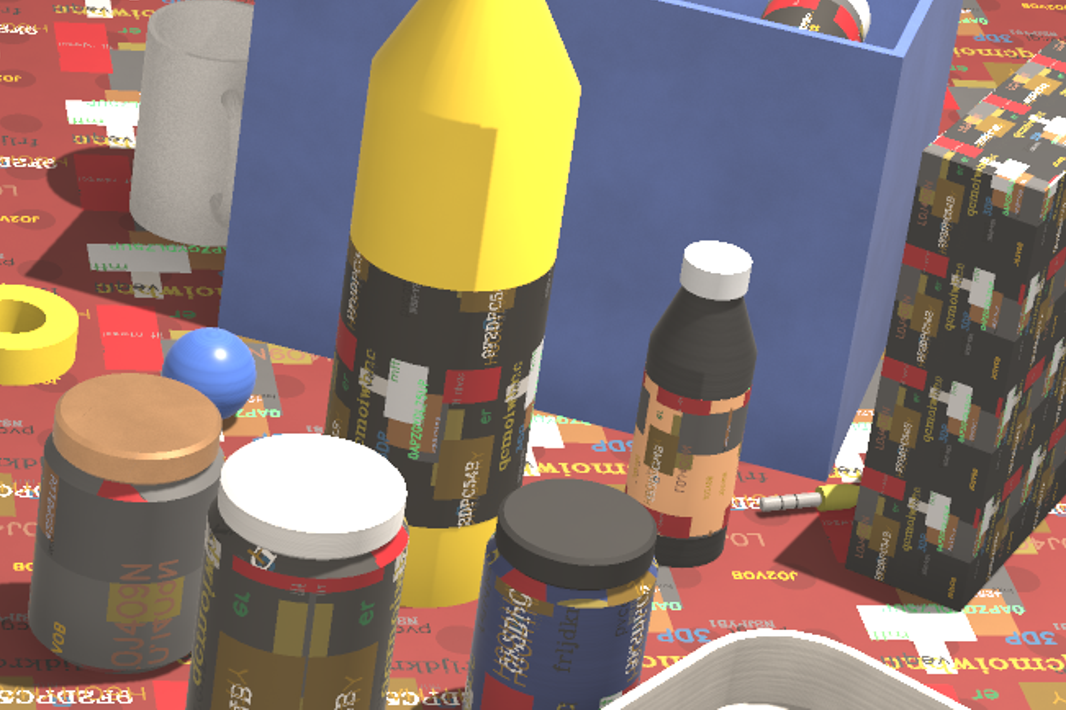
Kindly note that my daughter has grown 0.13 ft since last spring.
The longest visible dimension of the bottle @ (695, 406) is 0.5 ft.
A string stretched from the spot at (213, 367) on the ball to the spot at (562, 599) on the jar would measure 0.9 ft.
